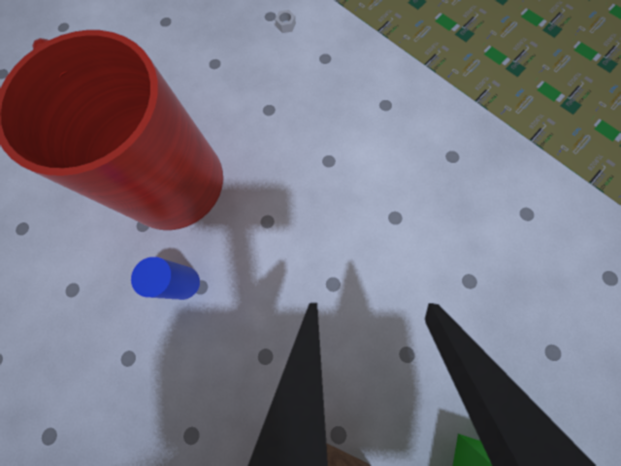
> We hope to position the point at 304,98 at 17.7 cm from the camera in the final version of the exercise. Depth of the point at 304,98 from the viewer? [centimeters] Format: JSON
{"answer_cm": 22}
